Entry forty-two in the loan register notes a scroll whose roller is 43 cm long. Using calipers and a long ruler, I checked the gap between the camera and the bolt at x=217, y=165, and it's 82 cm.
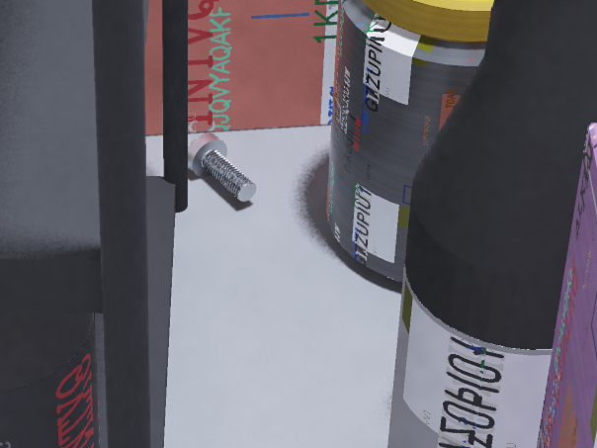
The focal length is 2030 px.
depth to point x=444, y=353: 58 cm
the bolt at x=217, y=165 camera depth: 82 cm
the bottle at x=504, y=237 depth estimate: 55 cm
